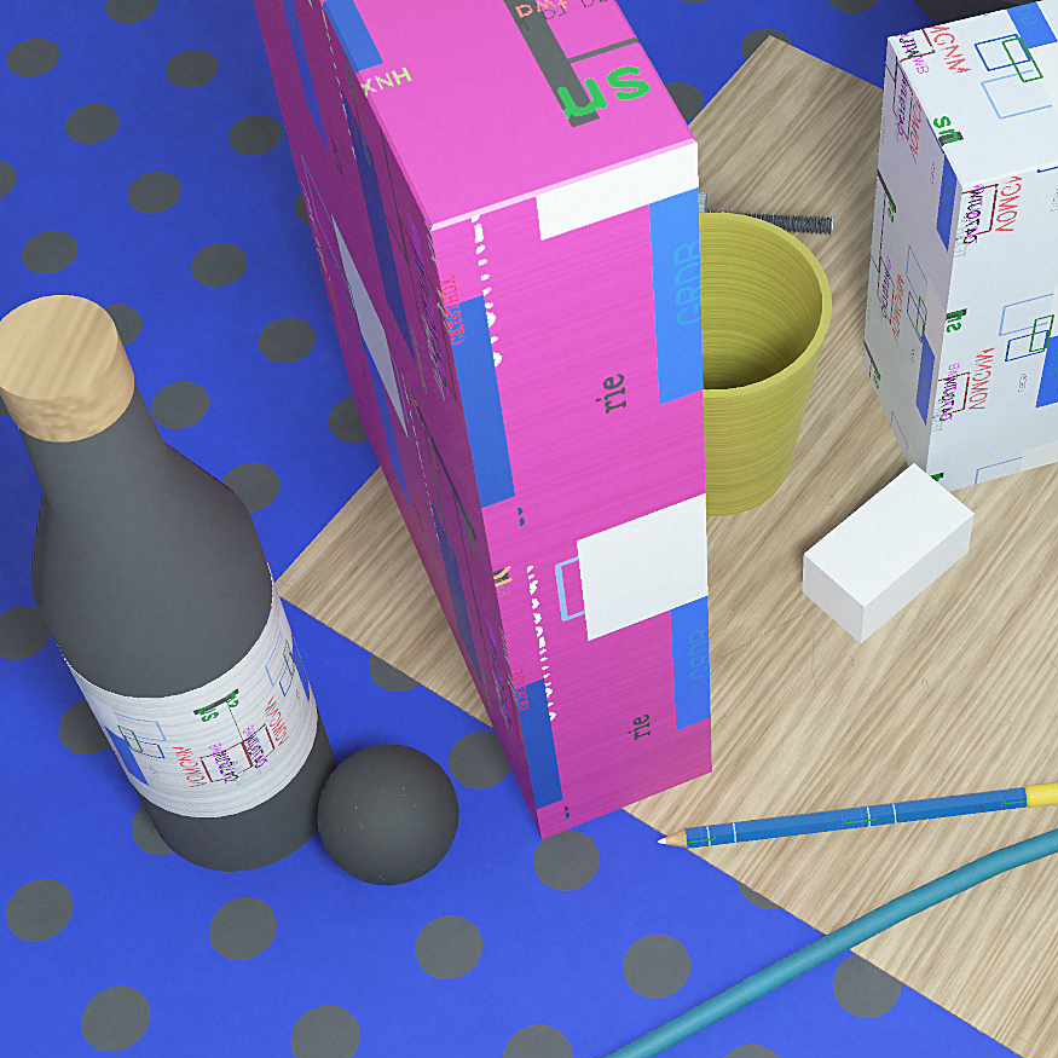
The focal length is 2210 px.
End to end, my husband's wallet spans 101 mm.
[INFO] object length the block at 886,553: 57 mm
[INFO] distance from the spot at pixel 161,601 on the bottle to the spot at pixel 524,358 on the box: 136 mm
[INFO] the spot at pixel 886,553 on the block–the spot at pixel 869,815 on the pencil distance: 87 mm
